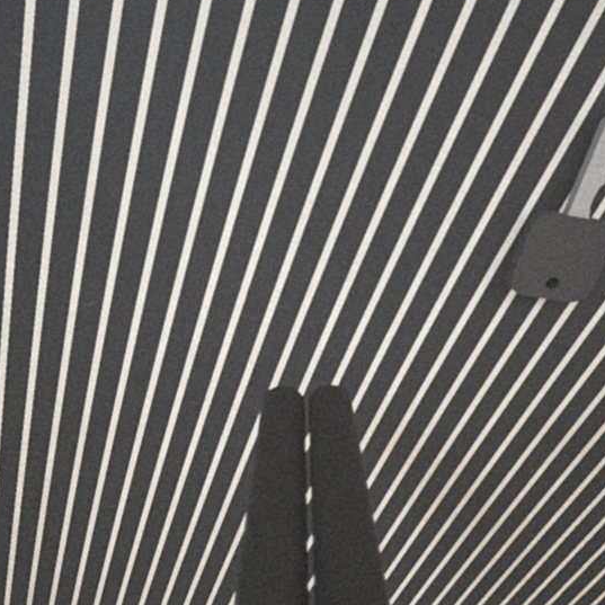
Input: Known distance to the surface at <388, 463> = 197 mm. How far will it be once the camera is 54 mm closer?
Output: That comes to 143 mm.
